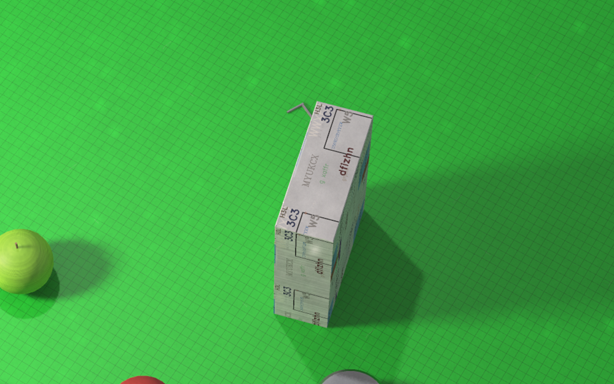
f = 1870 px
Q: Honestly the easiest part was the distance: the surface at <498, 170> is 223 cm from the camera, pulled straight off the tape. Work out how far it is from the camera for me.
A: 223 cm.
